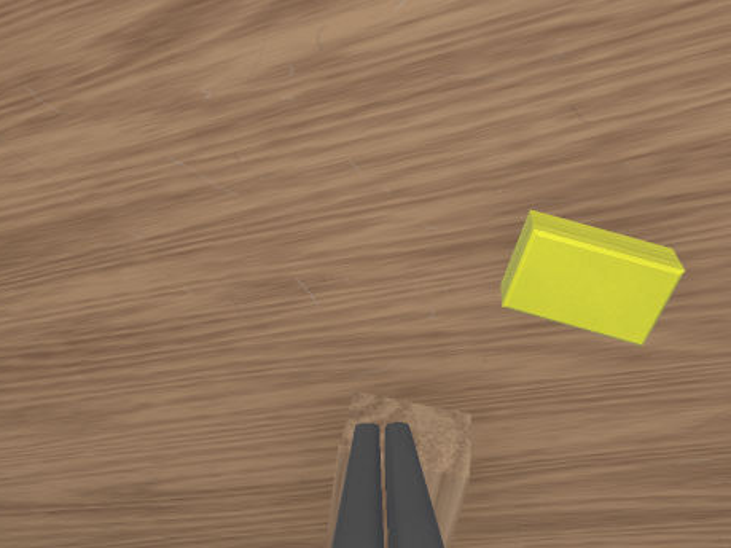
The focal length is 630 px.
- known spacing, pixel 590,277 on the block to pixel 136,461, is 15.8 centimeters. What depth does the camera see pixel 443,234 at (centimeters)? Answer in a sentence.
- It's 15.4 centimeters away.
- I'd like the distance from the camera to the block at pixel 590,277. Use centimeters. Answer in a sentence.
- The camera is 13.9 centimeters from the block at pixel 590,277.
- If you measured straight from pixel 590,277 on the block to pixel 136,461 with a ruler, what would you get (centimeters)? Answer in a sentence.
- The answer is 15.8 centimeters.
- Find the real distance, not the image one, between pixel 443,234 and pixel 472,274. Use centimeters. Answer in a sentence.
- I get 1.3 centimeters.
